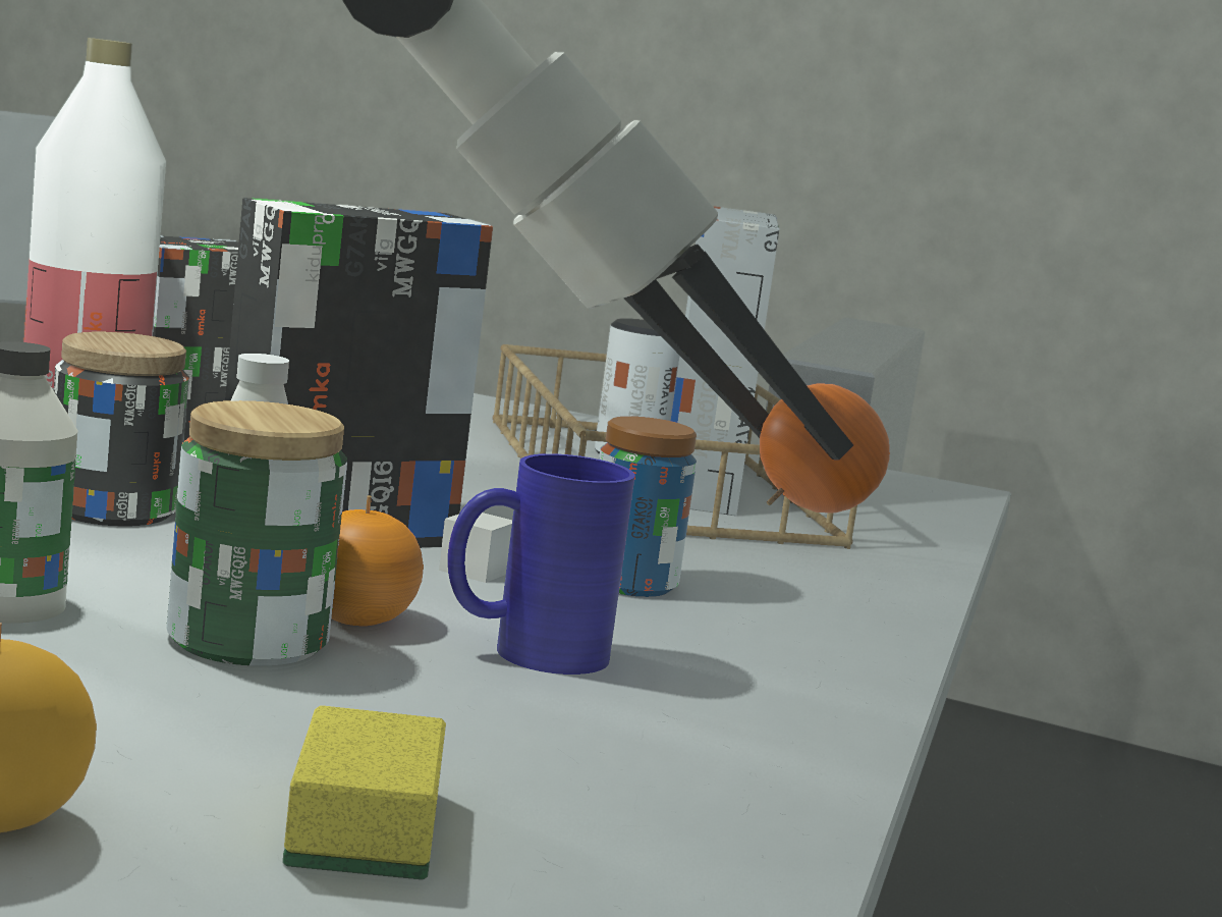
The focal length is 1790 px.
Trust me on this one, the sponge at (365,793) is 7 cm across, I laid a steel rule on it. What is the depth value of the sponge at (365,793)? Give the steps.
Real size = 7.0 cm, as given
Endpoints: (290, 784), (436, 799)
Size in the image = sqrt((436 - 290)**2 + (799 - 784)**2) = 147 px
Distance from the camera = focal length * real size / size in the image = 1790 * 7.0 / 147 = 85.2 cm
